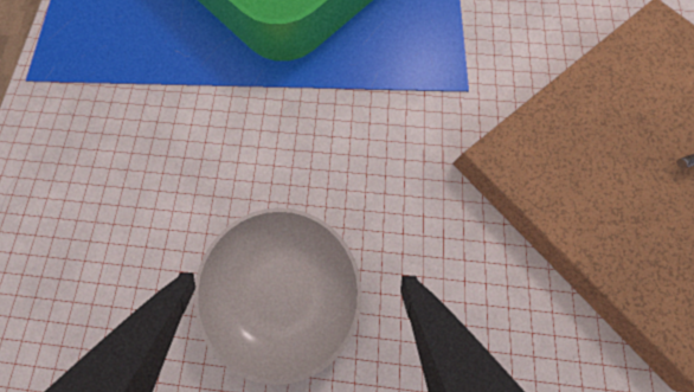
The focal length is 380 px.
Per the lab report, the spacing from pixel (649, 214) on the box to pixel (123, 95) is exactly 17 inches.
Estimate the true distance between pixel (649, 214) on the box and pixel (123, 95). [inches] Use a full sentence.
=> Between pixel (649, 214) on the box and pixel (123, 95), the distance is 17 inches.
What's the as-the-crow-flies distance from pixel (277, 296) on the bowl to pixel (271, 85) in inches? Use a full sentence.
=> Measured in 3D, the distance from pixel (277, 296) on the bowl to pixel (271, 85) is 7 inches.
